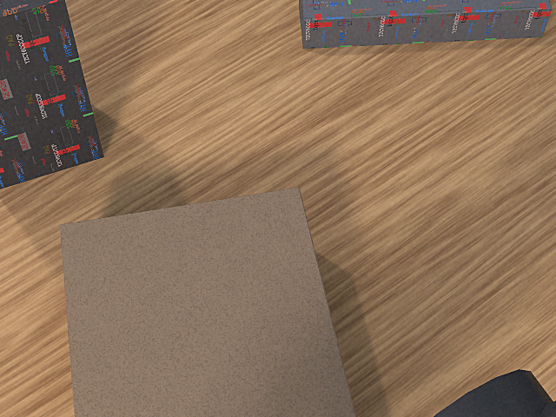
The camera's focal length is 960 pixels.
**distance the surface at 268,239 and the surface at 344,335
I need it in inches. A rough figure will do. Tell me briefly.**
The surface at 268,239 and the surface at 344,335 are 4 inches apart.

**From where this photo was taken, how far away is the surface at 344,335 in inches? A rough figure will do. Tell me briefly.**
The surface at 344,335 is at a depth of 26 inches.

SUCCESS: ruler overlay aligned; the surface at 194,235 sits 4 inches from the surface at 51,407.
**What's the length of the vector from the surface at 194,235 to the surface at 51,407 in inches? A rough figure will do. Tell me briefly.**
The surface at 194,235 and the surface at 51,407 are 4 inches apart.

